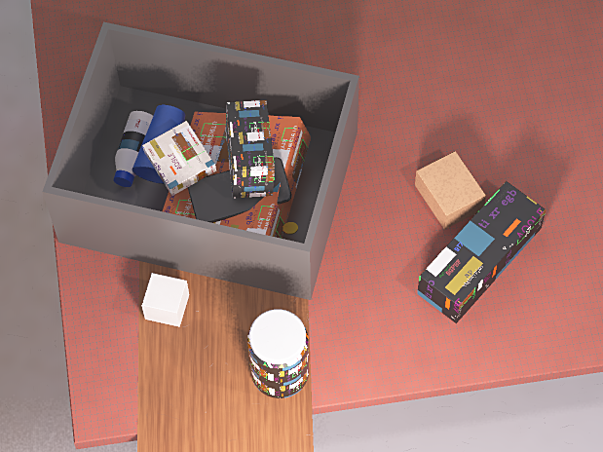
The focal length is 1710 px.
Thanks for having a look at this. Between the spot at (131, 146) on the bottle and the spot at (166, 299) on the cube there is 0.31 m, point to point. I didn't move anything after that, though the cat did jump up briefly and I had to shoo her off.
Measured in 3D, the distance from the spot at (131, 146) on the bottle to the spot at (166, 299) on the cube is 0.31 m.
